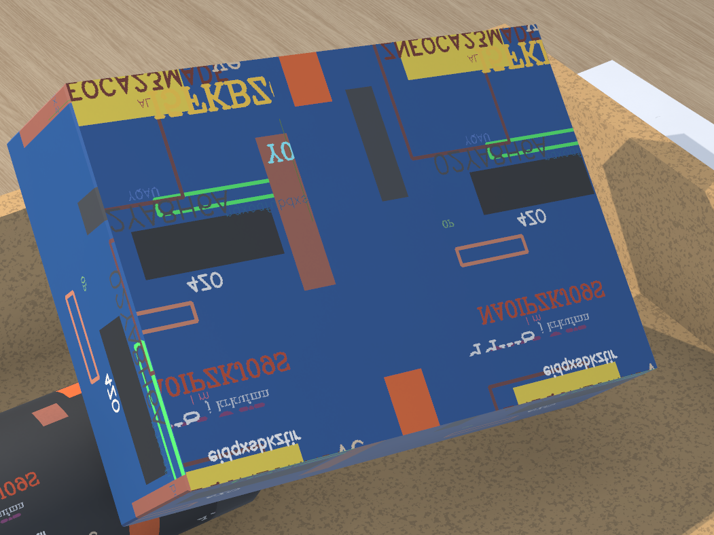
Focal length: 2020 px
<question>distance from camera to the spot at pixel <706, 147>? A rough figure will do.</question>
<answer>98 cm.</answer>
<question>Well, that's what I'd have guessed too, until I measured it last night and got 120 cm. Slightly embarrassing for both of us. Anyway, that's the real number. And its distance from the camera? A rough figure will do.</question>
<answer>120 cm.</answer>
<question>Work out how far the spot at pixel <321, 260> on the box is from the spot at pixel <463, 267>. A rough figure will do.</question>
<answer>7 cm.</answer>
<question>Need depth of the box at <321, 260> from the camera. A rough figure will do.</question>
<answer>86 cm.</answer>
